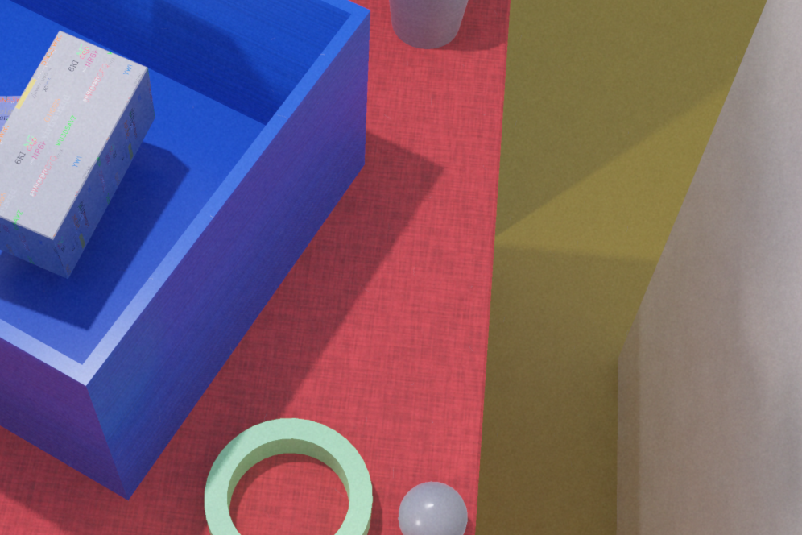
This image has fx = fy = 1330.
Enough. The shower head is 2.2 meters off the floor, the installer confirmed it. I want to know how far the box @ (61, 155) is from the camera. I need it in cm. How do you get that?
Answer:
Actual size ~ 14.9 cm
Opposite edges: (7, 252), (114, 54)
Apparent size = sqrt((114 - 7)**2 + (252 - 54)**2) = 225 px
Distance = focal length * actual size / apparent size = 1330 * 14.9 / 225 = 88.1 cm
